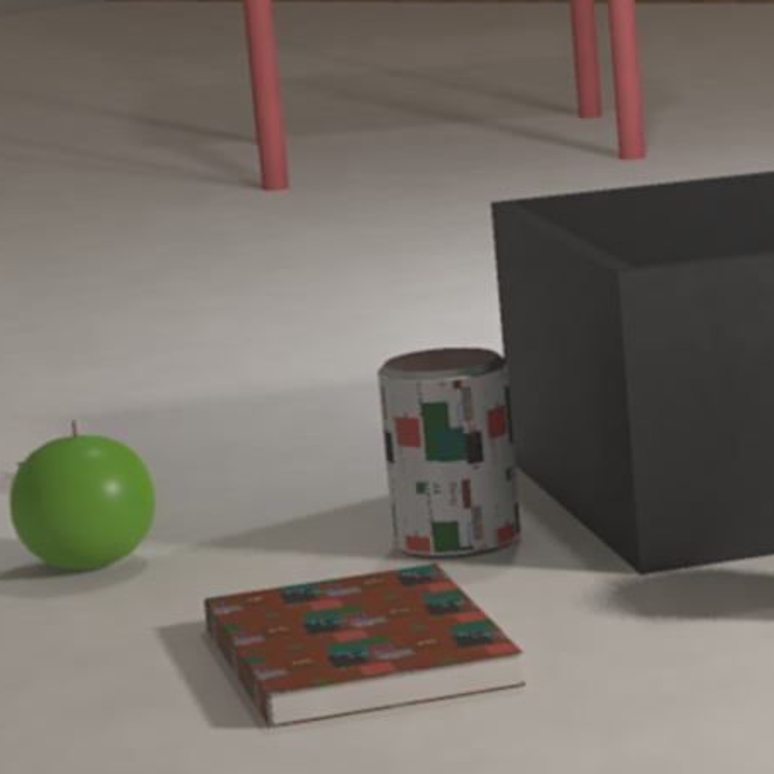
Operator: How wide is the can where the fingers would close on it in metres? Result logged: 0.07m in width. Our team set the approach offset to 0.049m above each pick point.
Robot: 0.07
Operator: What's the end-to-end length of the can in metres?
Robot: 0.12
